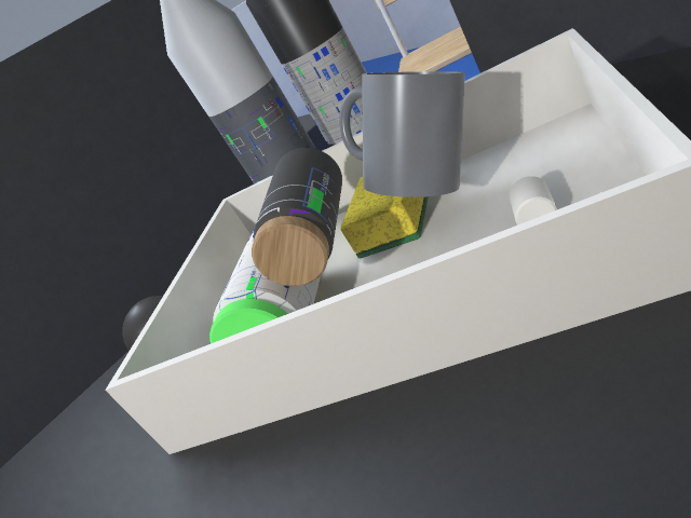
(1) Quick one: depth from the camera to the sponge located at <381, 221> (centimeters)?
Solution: Roughly 51.2 centimetres from the viewpoint.
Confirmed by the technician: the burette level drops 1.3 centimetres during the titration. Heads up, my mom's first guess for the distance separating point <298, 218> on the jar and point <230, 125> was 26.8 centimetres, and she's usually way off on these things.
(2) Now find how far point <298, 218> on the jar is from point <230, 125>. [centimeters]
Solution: roughly 28 centimetres
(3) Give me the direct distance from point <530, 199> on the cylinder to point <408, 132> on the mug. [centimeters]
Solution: About 10.5 centimetres apart.
